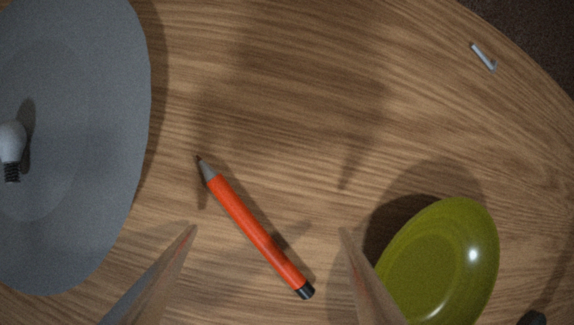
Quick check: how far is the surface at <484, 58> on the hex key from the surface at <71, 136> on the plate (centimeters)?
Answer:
32.3 cm or so.
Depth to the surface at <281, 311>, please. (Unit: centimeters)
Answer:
Maybe 14.7 cm.
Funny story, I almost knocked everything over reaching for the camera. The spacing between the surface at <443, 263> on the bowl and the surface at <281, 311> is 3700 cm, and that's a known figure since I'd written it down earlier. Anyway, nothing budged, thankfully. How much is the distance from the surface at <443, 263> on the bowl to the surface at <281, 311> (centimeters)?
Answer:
That 3700 cm doesn't fit this picture. I'd estimate 12 cm.
